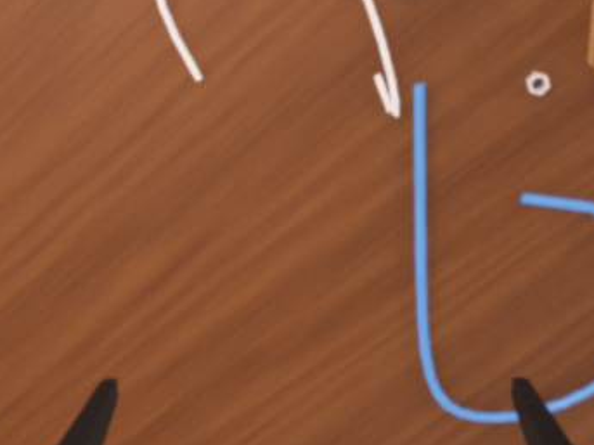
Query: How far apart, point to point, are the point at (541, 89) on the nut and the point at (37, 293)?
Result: They're about 28.9 centimeters apart.
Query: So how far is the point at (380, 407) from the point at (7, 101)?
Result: About 26.2 centimeters.
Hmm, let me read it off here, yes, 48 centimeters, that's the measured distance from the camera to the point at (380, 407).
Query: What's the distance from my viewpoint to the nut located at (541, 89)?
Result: 39.8 centimeters from the camera.
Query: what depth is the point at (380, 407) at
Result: 48 centimeters, as you mentioned.
